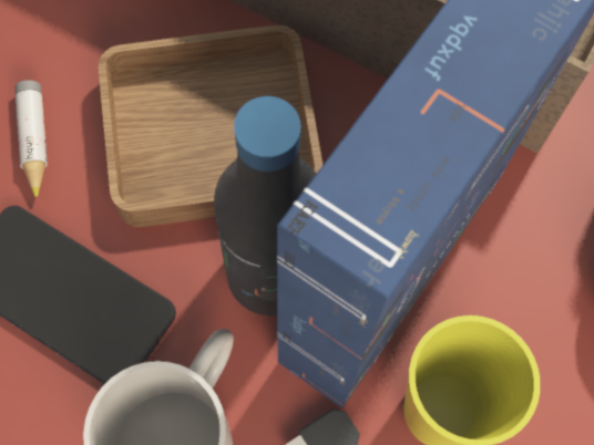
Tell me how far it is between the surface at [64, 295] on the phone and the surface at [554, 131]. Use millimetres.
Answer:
Roughly 359mm in a straight line.
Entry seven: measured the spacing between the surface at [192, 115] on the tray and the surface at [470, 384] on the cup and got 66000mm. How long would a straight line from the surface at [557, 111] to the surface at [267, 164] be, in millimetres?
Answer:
Straight line: 264mm.
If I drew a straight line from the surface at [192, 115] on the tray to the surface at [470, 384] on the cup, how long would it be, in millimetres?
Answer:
Roughly 266mm. The 66000mm figure must have the wrong number or unit.
